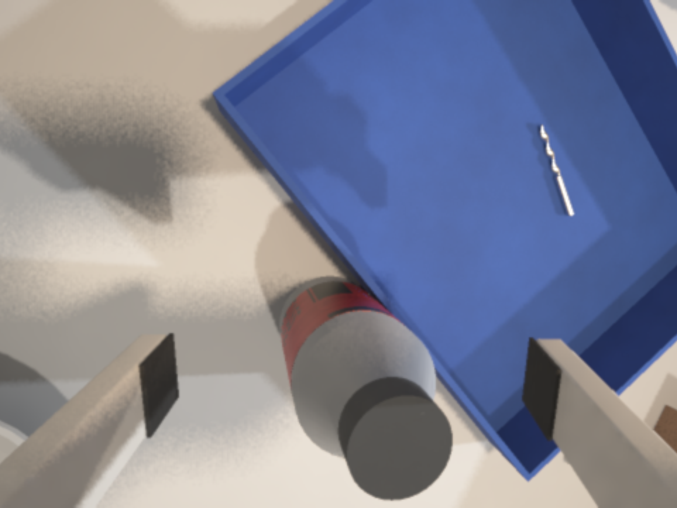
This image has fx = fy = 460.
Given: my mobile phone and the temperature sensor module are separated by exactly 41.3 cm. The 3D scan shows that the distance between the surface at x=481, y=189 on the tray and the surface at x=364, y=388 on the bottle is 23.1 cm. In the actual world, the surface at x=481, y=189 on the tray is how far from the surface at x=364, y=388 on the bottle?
23.1 cm

